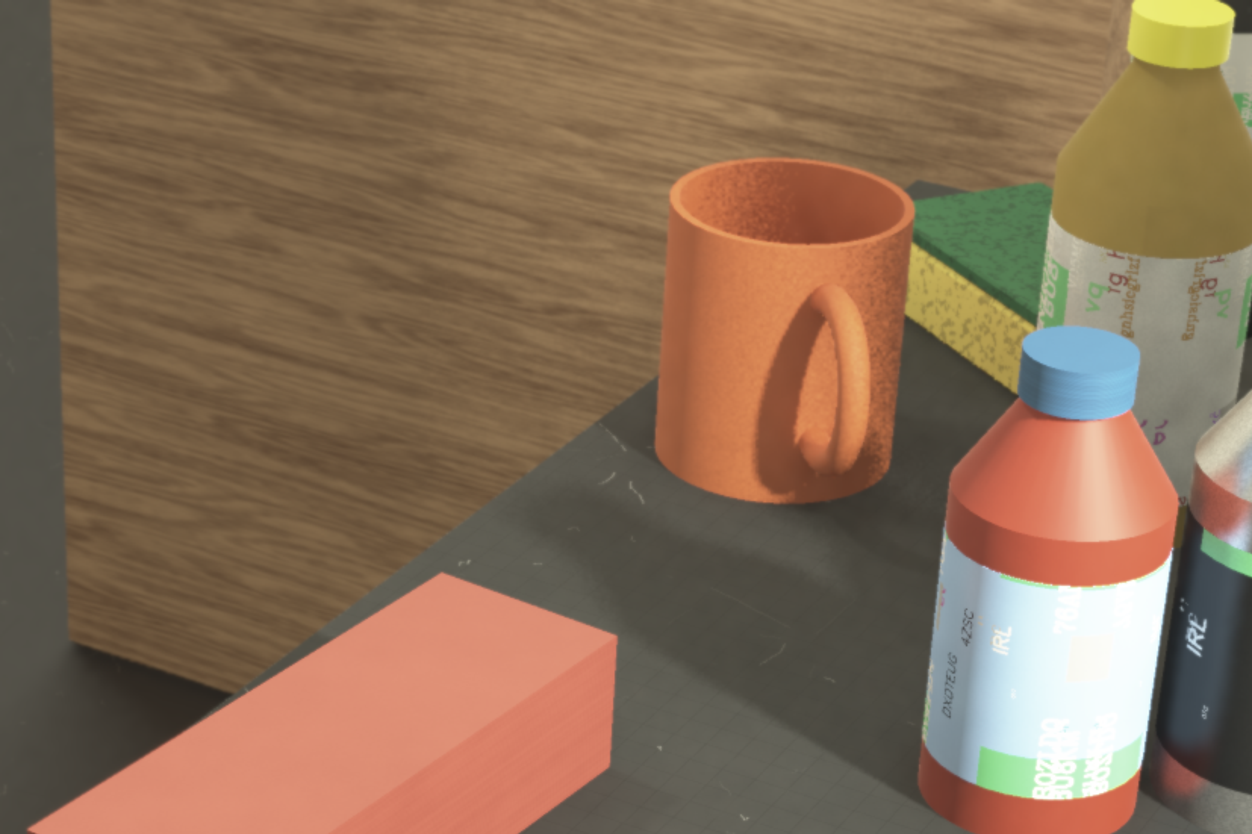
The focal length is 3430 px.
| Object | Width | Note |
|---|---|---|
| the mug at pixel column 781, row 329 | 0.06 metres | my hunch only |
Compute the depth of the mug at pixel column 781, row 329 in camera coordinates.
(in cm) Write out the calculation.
True size ≈ 7.6 cm
Edge pixels: (662, 323), (900, 338)
Size in pixels = sqrt((900 - 662)^2 + (338 - 323)^2) = 238 px
Depth = focal length * true size / size in pixels = 3430 * 7.6 / 238 = 109.5 cm
